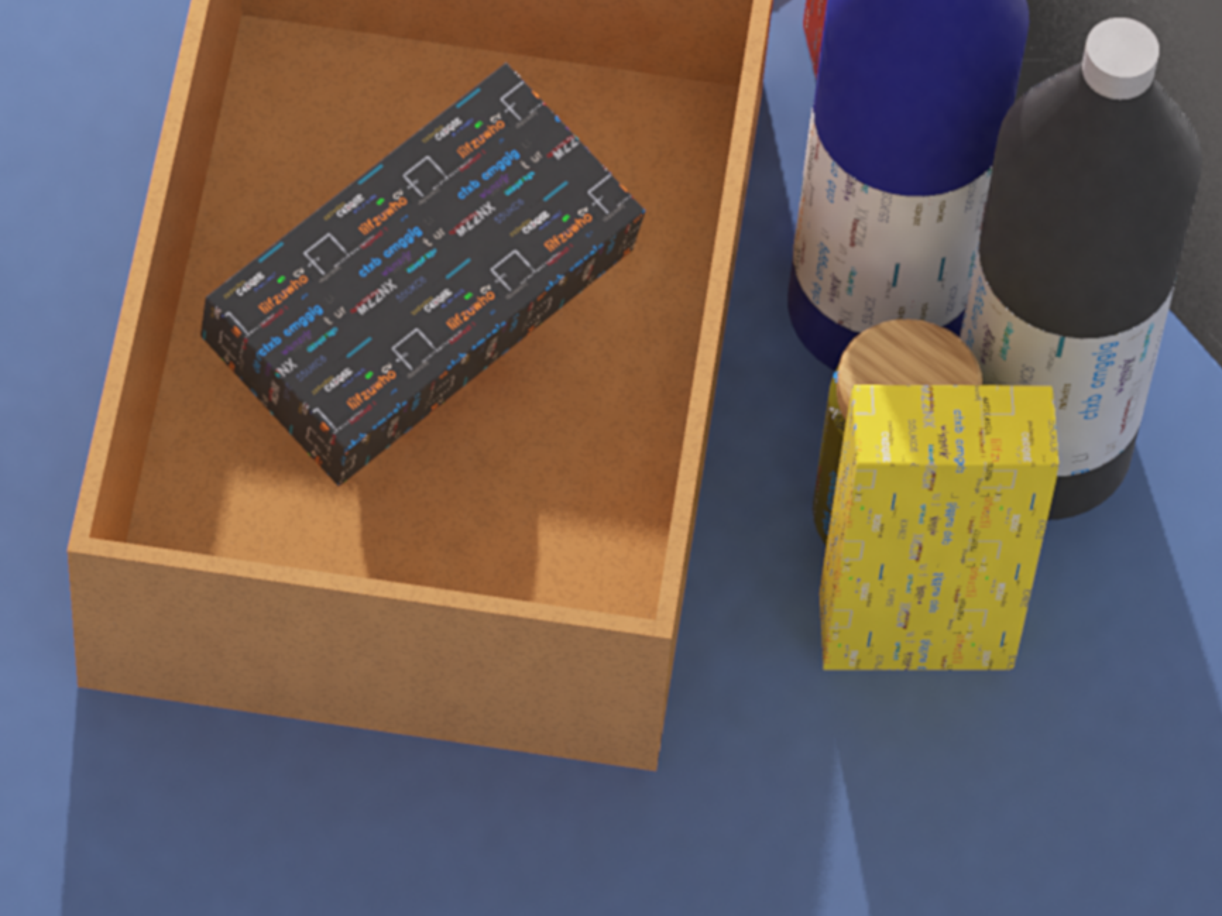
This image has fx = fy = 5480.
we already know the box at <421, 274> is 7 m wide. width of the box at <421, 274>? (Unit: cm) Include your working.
7 m can't be right, so I'll go by the picture.
Distance ~ 242.4 cm
Edge pixels: (350, 183), (493, 360)
Span in the image = sqrt((493 - 350)**2 + (360 - 183)**2) = 228 px
Physical span = distance * span in the image / focal length = 242.4 * 228 / 5480 = 10.1 cm
